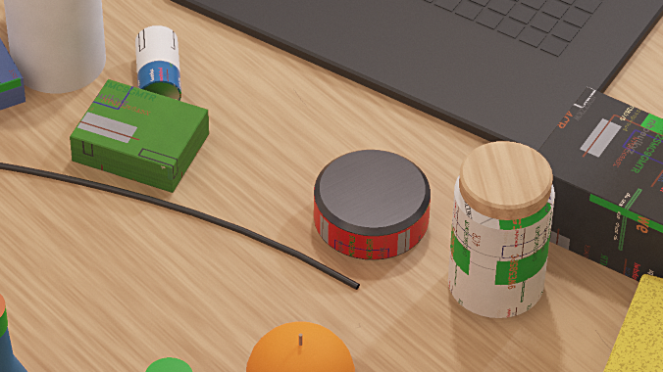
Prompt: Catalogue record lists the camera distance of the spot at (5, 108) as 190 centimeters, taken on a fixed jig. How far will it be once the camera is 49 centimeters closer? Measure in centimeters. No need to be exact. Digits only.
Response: 141

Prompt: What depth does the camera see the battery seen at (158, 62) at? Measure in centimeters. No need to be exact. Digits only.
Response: 189

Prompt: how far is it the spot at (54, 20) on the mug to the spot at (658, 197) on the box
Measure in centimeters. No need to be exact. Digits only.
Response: 47

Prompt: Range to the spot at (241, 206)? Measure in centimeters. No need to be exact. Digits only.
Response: 184

